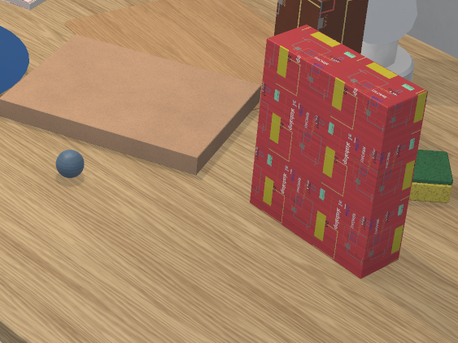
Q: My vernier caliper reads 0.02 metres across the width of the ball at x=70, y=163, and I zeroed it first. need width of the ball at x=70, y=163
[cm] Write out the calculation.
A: True span = 2.0 cm (as stated)
No estimate is needed, so the answer is 2.0 cm.
